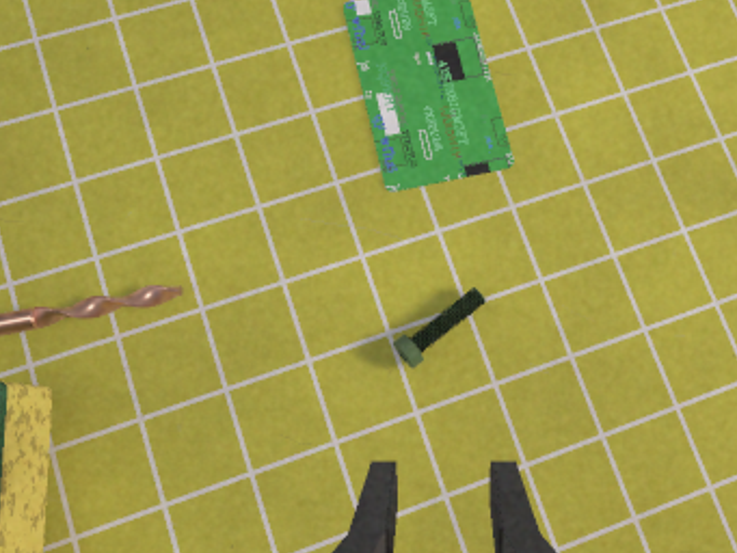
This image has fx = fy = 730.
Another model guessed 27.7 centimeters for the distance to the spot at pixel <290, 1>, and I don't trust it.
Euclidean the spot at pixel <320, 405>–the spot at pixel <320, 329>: 2.8 centimeters
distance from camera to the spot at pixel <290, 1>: 30.7 centimeters
